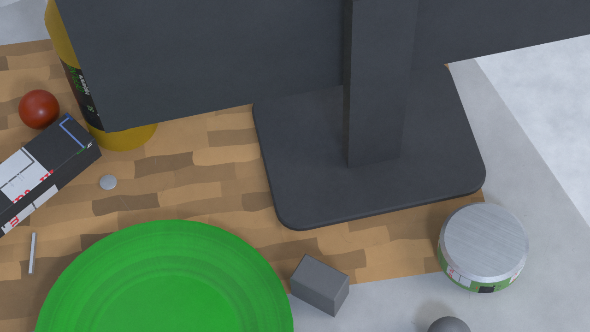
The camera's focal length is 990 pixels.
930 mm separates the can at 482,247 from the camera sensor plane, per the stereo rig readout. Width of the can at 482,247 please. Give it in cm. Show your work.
Depth = 93.0 cm (as stated)
Edges: (440, 232), (524, 263)
Size in the image = √((524 - 440)² + (263 - 232)²) = 90 px
True size = depth · size in the image / focal length = 93.0 · 90 / 990 = 8.5 cm
